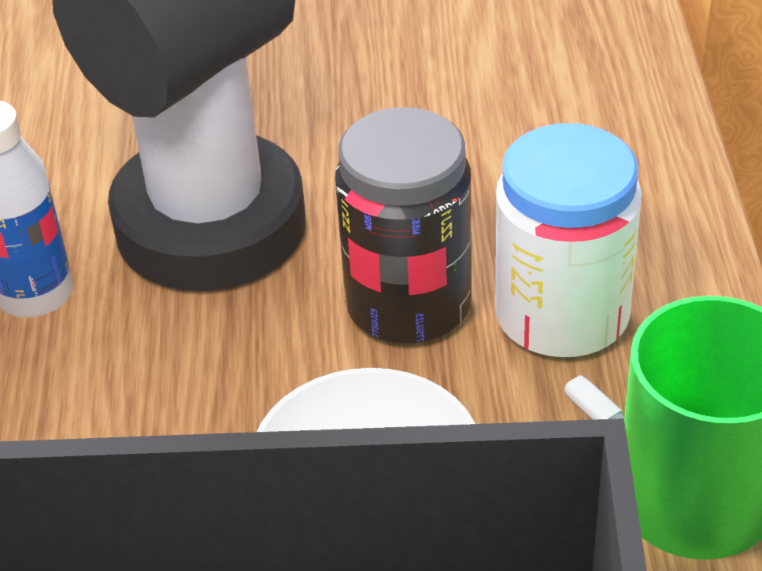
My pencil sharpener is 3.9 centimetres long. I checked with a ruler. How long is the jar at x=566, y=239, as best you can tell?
roughly 13 centimetres
